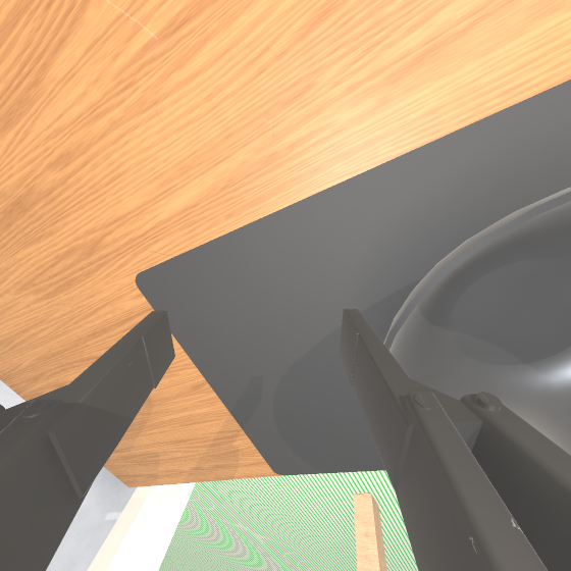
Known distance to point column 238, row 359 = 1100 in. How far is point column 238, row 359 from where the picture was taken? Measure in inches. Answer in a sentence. I think there's been a mix-up: it looks like 8.4 in, not 1100 in.
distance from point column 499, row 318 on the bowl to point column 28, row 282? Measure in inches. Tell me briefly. Estimated: 14.3 in.
